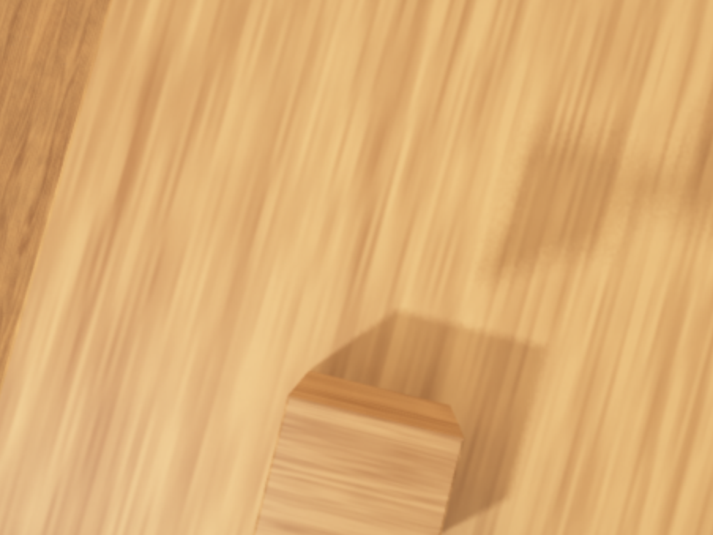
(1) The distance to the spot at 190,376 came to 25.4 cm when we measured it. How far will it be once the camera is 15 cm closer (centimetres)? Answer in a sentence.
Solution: Going by the figure you gave, it's 10.4 cm.
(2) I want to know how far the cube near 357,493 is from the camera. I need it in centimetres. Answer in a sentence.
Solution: The depth is 19.9 cm.
